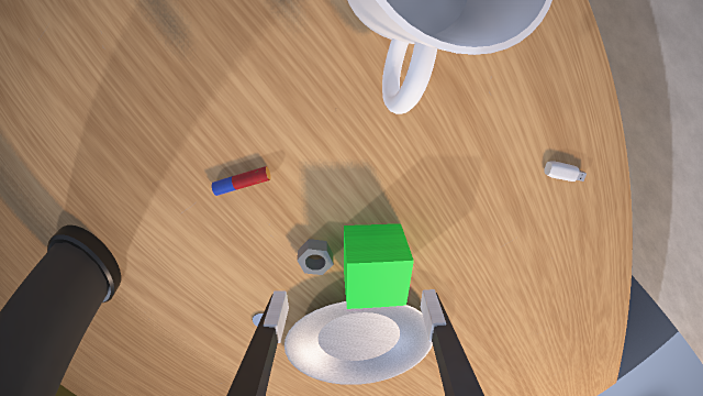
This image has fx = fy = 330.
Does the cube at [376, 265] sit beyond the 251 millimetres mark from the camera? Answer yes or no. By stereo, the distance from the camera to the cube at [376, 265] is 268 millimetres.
Yes.

